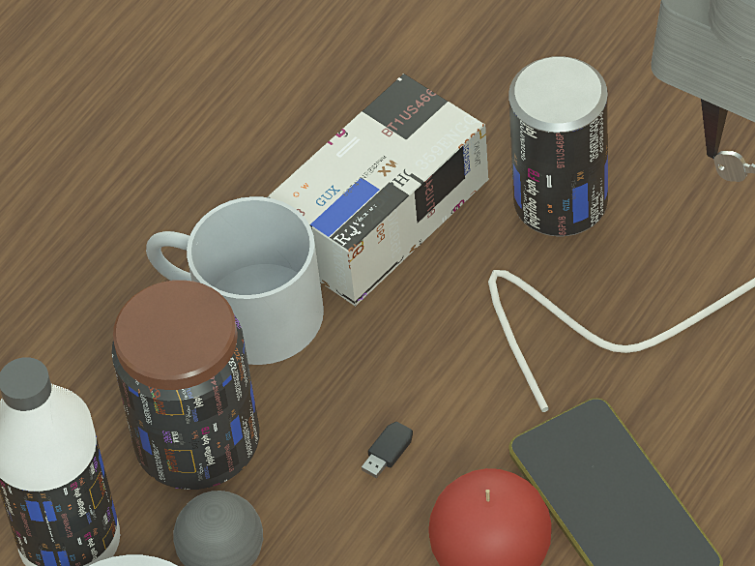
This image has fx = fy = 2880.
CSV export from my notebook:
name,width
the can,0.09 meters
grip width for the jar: 0.11 meters
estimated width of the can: 0.09 meters
